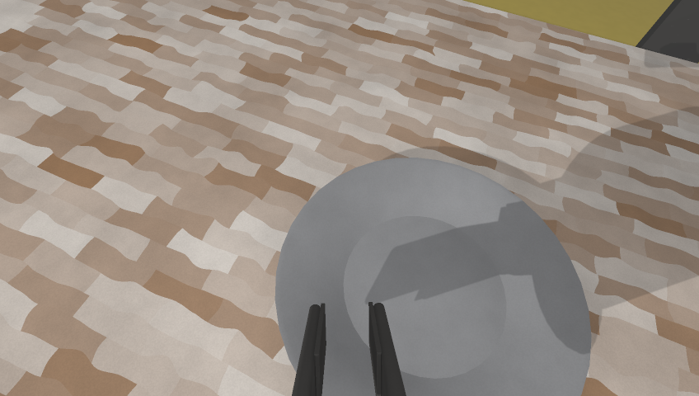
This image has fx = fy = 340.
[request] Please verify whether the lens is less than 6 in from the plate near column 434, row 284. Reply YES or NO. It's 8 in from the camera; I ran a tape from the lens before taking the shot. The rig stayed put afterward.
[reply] NO
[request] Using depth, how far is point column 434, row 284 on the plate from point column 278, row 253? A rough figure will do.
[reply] 4 in
